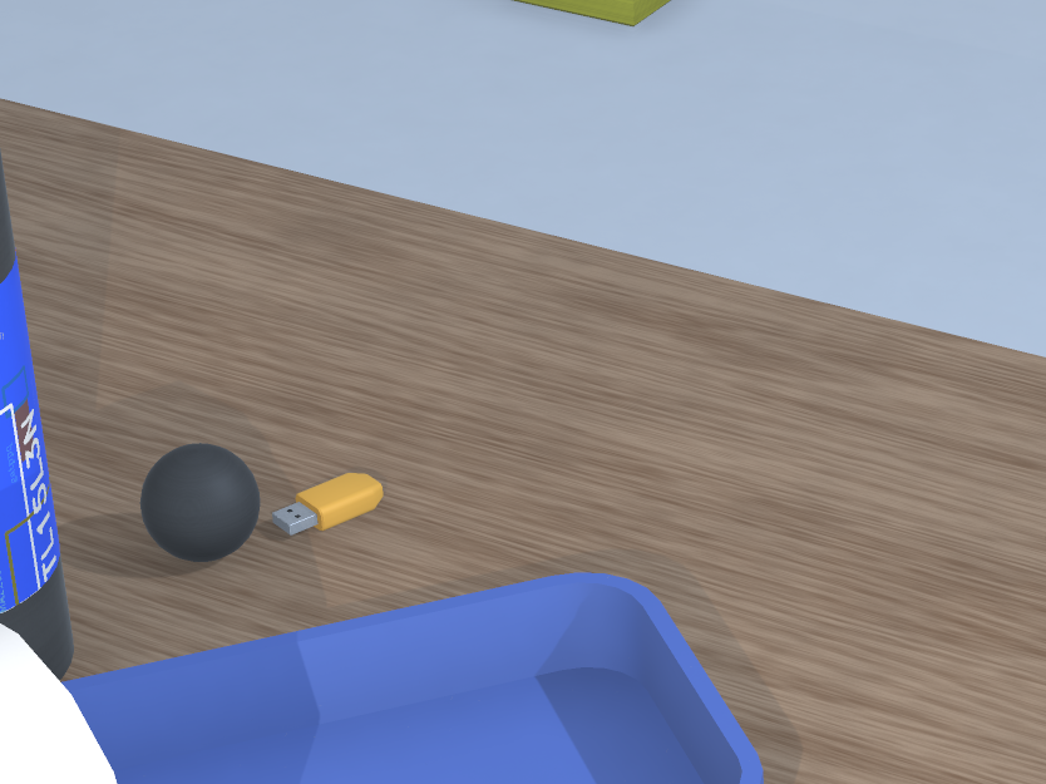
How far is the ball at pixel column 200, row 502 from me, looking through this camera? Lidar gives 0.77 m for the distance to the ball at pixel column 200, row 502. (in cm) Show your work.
Distance ≈ 77.0 cm, as given
There's nothing to calculate: the depth is 77.0 cm.
